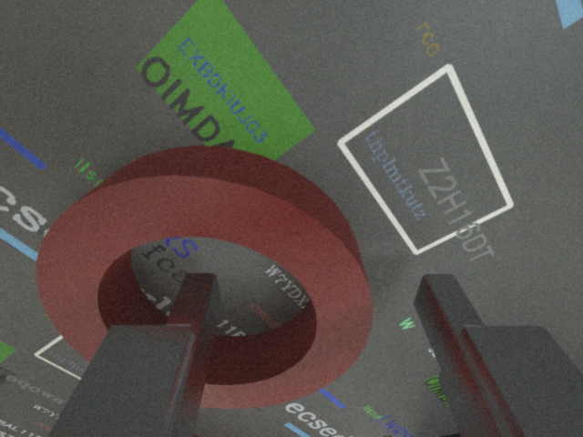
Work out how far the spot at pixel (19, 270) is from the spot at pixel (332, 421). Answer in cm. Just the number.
18.6
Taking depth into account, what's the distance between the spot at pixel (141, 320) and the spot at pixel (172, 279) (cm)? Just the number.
2.1
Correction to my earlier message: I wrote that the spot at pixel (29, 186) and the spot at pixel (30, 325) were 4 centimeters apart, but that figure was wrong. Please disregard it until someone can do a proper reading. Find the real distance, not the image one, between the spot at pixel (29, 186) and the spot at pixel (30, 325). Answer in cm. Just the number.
8.3
